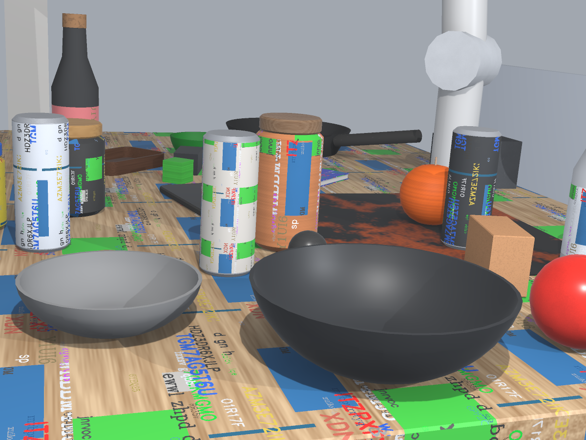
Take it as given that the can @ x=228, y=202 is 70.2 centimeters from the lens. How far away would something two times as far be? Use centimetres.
140.4 centimeters
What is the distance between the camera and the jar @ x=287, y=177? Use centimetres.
78.4 centimeters
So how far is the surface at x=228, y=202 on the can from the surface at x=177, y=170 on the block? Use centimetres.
42.1 centimeters
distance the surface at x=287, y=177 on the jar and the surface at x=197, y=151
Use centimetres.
44.3 centimeters
